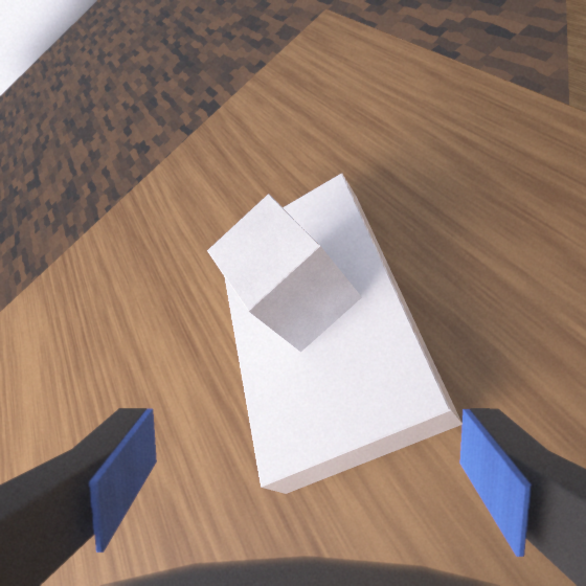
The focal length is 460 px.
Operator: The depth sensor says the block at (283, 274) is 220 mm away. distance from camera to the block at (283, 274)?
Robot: 220 mm
